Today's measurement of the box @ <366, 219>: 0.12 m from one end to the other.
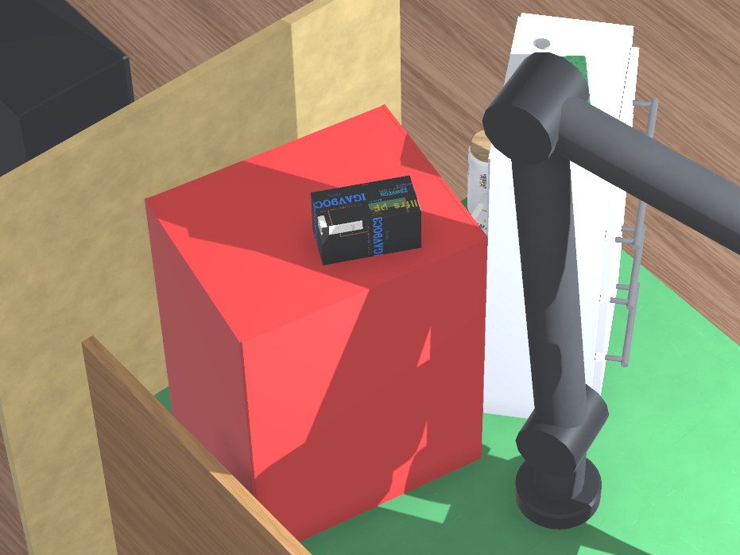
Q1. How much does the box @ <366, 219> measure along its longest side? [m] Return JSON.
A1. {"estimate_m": 0.12}

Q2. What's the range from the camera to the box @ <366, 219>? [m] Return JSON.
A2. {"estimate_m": 2.64}

